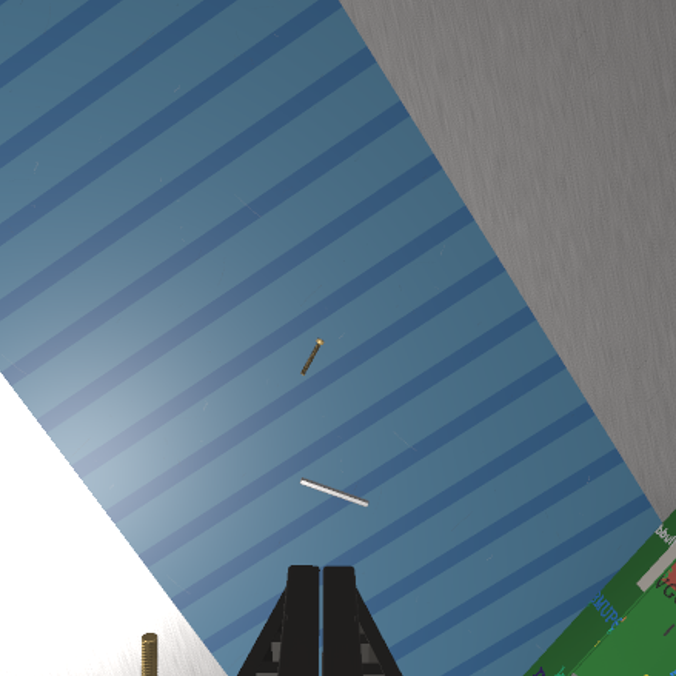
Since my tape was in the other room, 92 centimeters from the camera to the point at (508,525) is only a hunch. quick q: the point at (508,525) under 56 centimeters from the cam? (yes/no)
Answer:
yes
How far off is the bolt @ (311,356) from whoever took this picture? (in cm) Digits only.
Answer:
40
